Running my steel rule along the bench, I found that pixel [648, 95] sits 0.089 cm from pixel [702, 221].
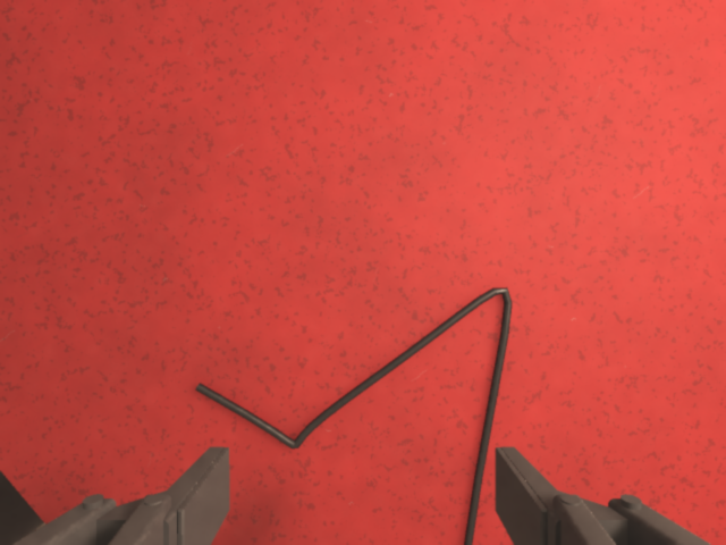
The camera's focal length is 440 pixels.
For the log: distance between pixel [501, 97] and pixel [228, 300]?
0.218 m

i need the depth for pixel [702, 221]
0.284 m

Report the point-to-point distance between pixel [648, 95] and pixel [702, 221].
It looks closer to 0.089 m, so I'd double-check that 0.089 cm.

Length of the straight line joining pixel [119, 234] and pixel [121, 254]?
0.013 m

